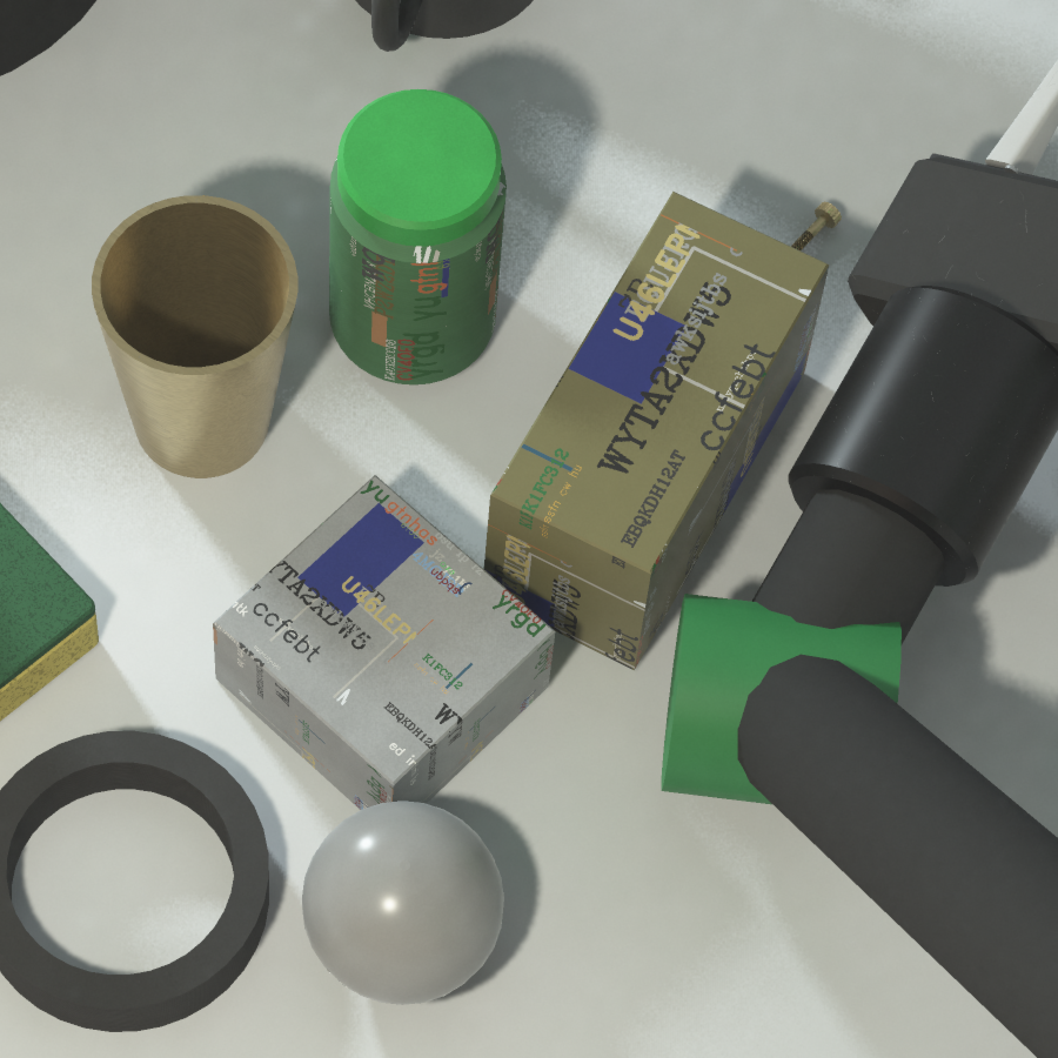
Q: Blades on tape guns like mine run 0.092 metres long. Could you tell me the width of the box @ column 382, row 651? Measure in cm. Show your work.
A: Depth ≈ 137.9 cm
Edges: (281, 560), (486, 746)
Apparent size = sqrt((486 - 281)^2 + (746 - 560)^2) = 277 px
Focal length ≈ 4050 px
Actual size = depth * apparent size / focal length = 137.9 * 277 / 4050 = 9.4 cm
